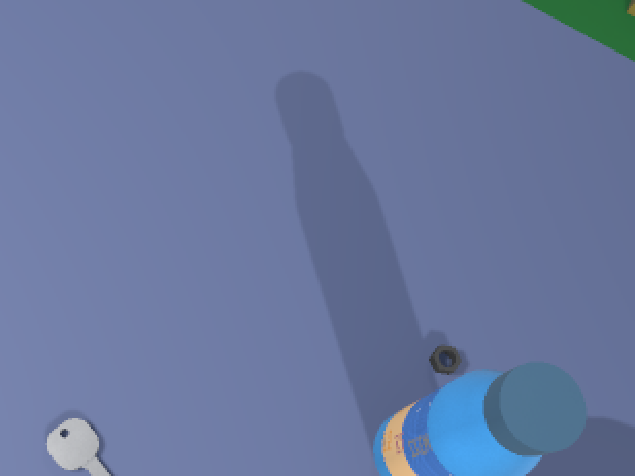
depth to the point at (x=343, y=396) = 37 cm
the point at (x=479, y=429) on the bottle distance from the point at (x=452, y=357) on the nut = 12.2 cm
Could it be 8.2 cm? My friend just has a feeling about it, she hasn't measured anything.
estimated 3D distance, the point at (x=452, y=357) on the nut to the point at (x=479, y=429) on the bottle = 12.2 cm
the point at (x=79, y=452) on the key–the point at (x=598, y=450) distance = 25.5 cm
